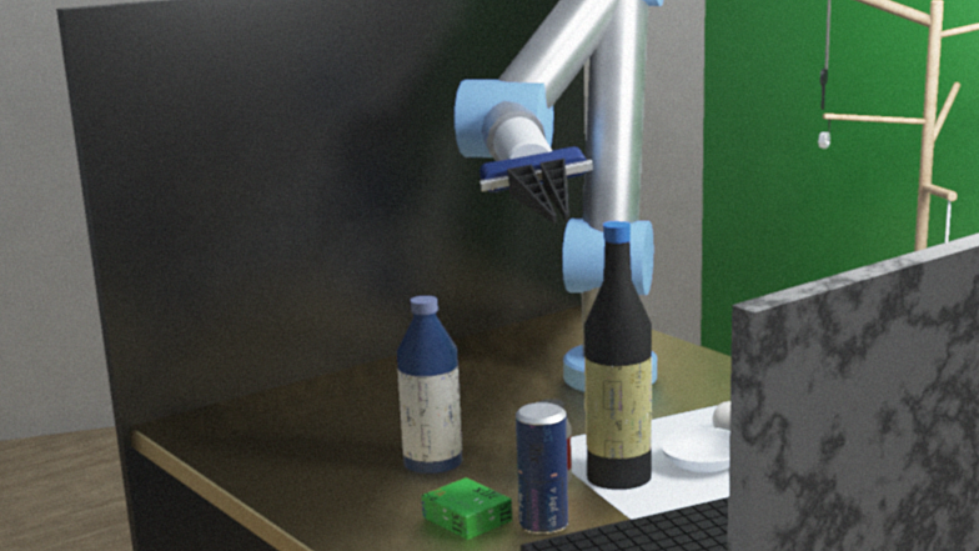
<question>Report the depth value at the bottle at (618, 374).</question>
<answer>1.59 meters</answer>
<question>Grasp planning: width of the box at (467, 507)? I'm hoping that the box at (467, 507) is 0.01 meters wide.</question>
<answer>0.08 meters</answer>
